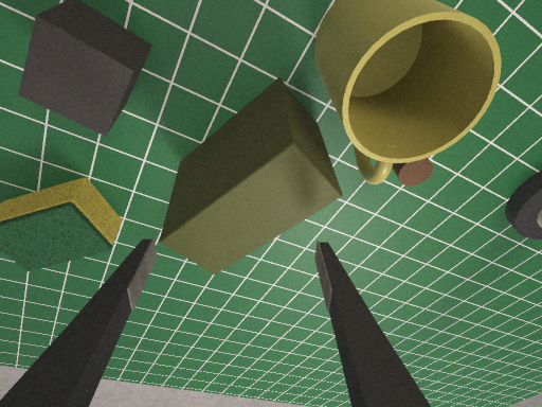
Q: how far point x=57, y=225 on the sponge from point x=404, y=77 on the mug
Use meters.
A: 0.292 m
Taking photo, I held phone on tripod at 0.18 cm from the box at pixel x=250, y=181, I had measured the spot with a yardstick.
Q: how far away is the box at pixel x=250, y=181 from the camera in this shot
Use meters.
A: That 0.18 cm doesn't fit this picture. I'd estimate 0.185 m.
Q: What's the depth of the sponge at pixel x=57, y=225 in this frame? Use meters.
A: 0.269 m
